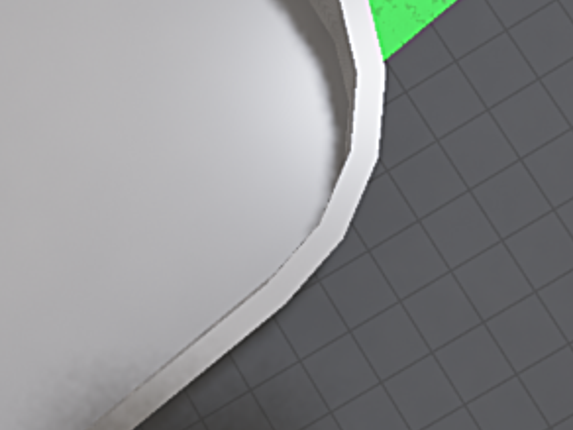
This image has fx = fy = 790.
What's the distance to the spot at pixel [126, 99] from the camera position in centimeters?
18.6 cm
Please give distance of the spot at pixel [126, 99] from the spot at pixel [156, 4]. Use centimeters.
2.4 cm
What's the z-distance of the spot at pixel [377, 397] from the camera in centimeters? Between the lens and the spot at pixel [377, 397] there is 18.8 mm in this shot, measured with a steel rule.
That 18.8 mm doesn't fit this picture. I'd estimate 18.8 cm.
